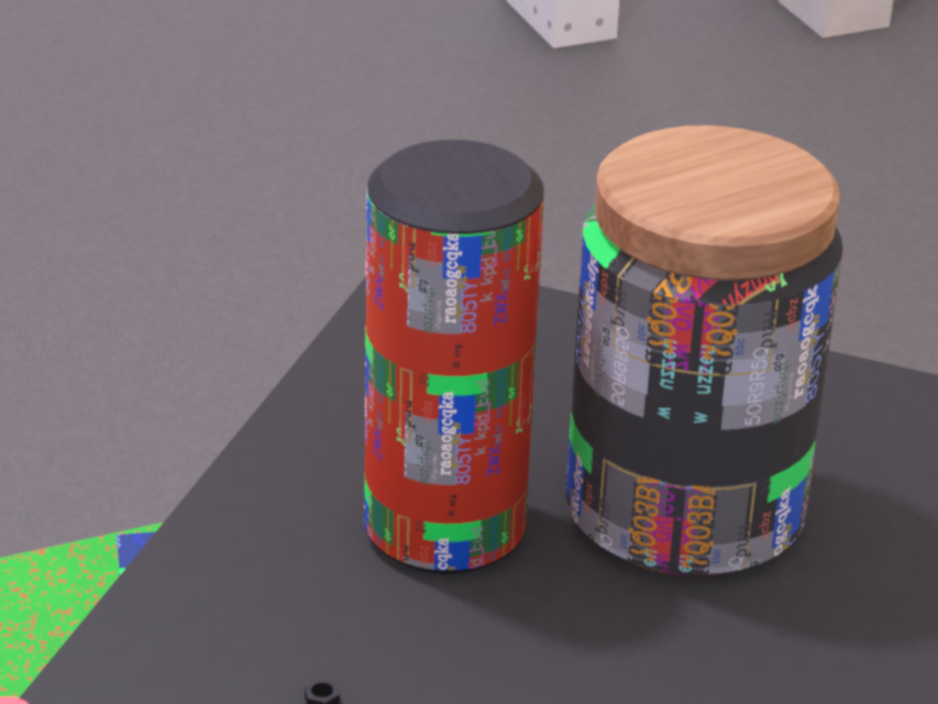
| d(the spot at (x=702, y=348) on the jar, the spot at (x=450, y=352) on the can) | 3 inches |
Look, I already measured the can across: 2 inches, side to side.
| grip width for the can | 2 inches |
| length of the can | 5.4 inches |
